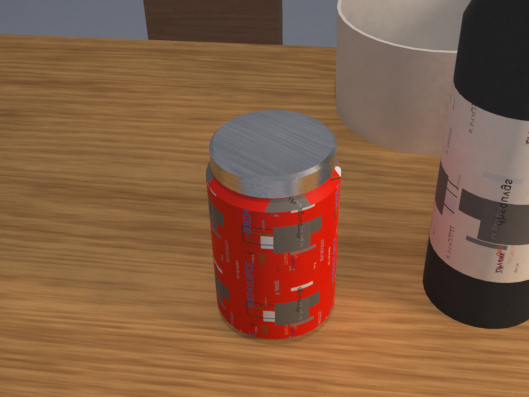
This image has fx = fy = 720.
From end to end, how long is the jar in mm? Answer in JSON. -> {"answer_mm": 137}
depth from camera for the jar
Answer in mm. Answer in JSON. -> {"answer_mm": 381}
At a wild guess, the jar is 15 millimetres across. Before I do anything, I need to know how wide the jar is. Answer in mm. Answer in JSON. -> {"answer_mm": 73}
